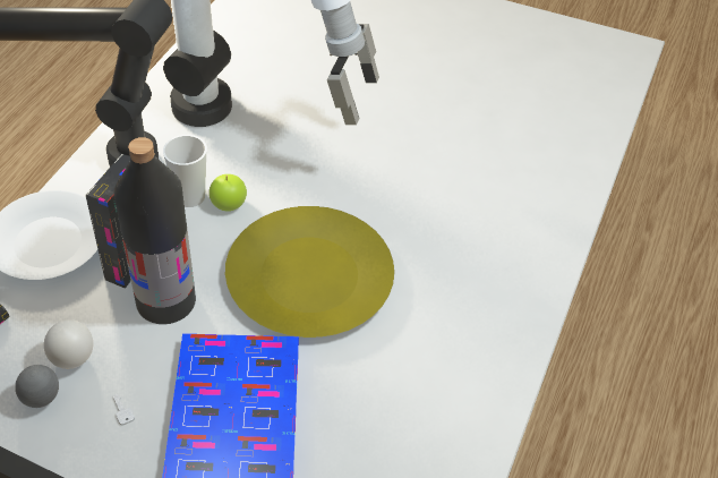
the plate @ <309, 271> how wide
About 0.25 meters across.
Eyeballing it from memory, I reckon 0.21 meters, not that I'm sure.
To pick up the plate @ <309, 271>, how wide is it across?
Probably around 0.25 meters.
